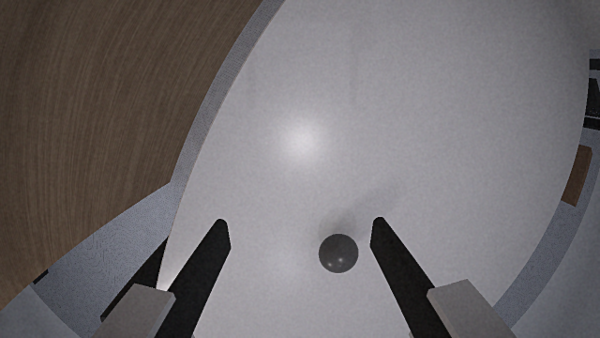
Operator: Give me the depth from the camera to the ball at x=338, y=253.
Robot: 0.188 m.
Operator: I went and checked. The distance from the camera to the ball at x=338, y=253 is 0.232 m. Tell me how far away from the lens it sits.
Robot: 0.232 m.
